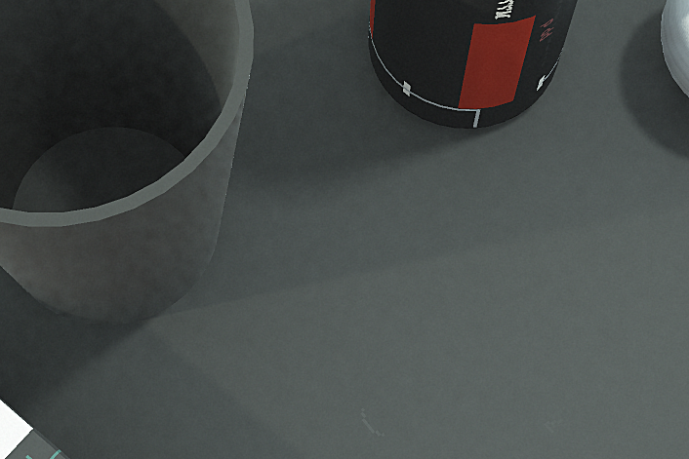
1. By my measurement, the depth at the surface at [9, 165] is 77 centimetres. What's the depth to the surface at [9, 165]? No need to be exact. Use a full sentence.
In camera coordinates, the surface at [9, 165] has a depth of 77 centimetres.
